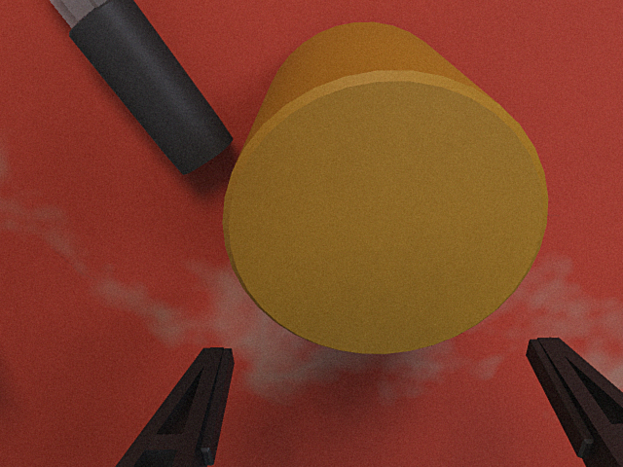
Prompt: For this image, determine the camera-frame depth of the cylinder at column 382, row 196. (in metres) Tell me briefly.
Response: Maybe 0.072 metres.

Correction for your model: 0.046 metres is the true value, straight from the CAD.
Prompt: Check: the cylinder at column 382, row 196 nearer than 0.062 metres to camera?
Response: Yep.

